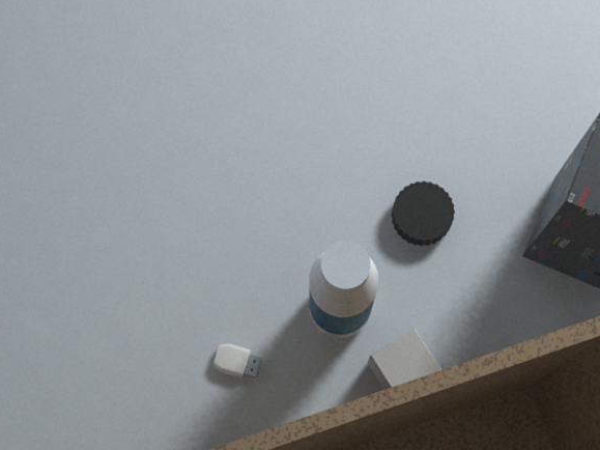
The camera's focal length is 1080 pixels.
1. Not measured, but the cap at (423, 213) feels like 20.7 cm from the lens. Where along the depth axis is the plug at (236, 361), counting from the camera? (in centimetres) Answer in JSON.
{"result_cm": 76}
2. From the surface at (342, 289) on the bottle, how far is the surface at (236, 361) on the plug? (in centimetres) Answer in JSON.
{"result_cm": 14.1}
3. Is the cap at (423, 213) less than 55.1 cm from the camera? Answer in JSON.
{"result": false}
